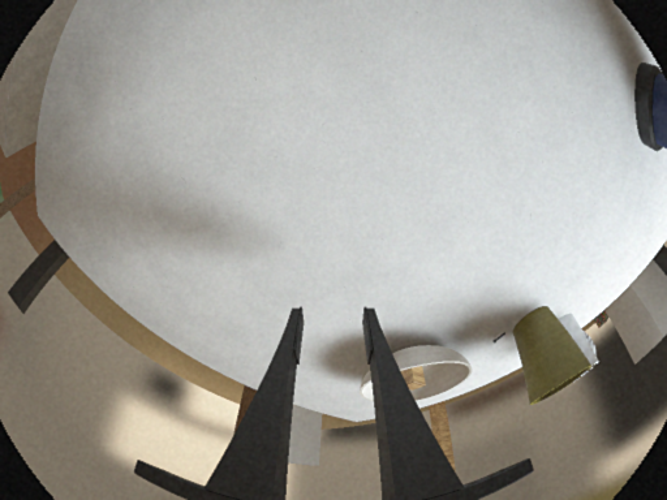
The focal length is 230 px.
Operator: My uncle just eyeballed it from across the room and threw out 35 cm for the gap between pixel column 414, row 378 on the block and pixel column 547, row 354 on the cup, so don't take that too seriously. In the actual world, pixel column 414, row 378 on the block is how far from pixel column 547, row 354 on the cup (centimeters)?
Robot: I get 14.7 cm.
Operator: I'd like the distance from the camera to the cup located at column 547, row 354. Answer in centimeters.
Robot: Approximately 14.3 cm.
